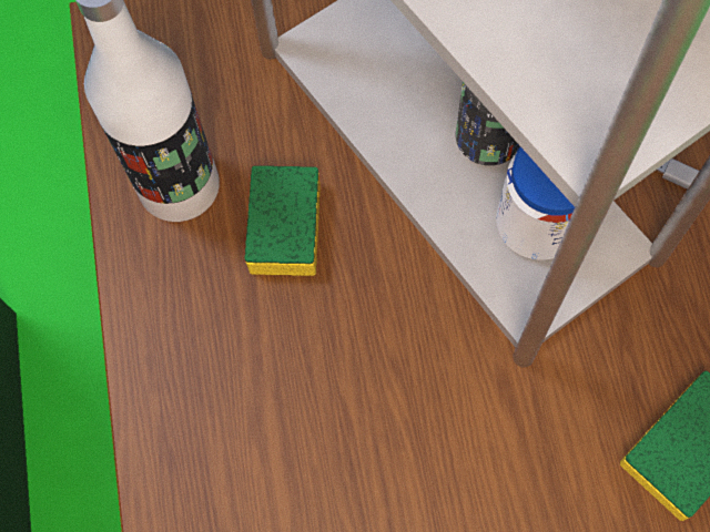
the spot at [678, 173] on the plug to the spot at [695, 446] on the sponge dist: 25.9cm
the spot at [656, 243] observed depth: 90cm
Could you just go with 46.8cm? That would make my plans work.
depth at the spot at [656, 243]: 90cm
